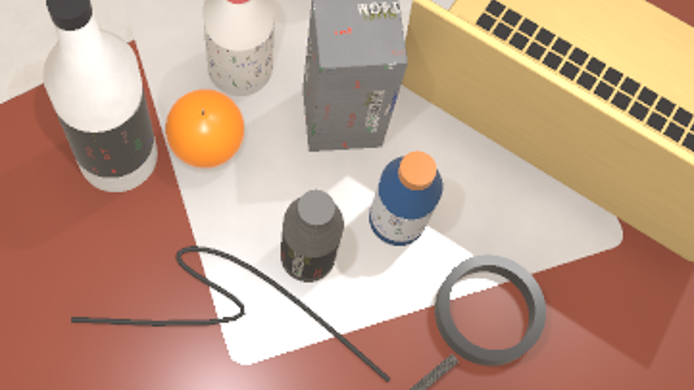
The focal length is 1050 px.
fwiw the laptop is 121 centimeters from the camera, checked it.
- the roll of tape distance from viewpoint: 111 centimeters.
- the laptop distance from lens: 121 centimeters.
